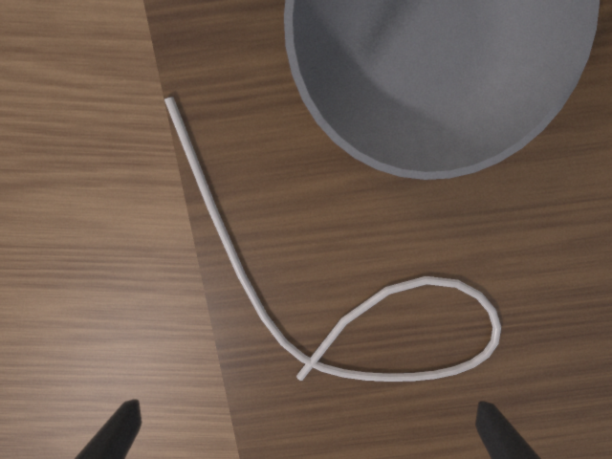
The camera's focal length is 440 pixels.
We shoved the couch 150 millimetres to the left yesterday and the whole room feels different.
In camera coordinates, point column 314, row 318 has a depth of 219 millimetres.
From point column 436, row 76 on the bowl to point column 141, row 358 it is 196 millimetres.
